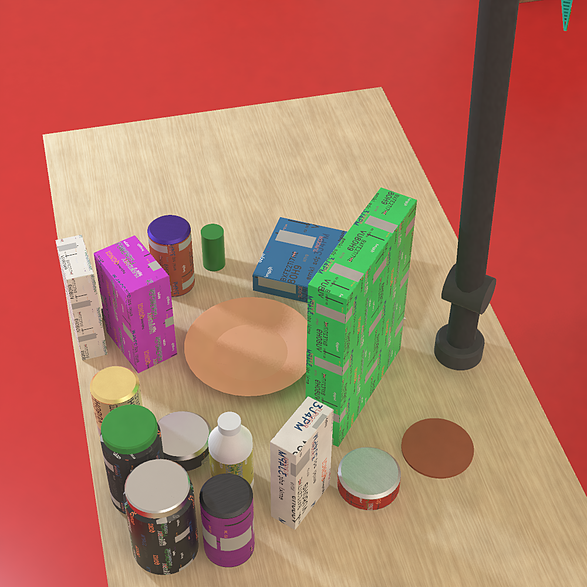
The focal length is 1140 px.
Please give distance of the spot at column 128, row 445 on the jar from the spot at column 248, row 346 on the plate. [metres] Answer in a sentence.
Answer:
Taking depth into account, the spot at column 128, row 445 on the jar and the spot at column 248, row 346 on the plate are 0.36 m apart.
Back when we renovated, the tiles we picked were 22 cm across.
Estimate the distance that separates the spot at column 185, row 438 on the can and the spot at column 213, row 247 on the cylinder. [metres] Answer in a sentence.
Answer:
In the real scene, the spot at column 185, row 438 on the can and the spot at column 213, row 247 on the cylinder are separated by 0.36 m, point to point.
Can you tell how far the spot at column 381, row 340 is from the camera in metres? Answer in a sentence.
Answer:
The spot at column 381, row 340 has a depth from the camera of 1.61 m.
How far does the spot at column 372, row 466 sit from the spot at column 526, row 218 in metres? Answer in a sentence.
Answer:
The vector from the spot at column 526, row 218 to the spot at column 372, row 466 has a length of 1.57 m.
